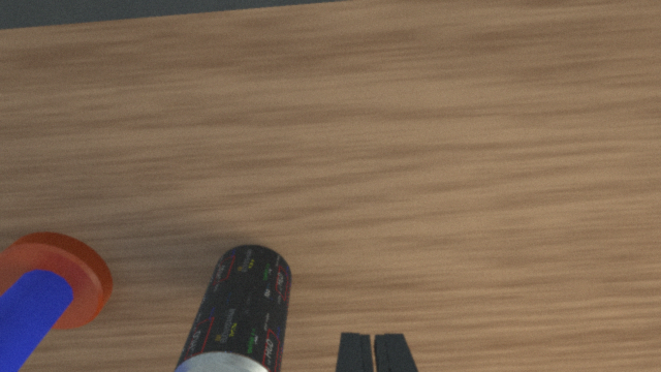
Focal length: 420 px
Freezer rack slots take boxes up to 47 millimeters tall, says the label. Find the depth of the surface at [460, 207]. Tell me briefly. Looks like 342 millimeters.
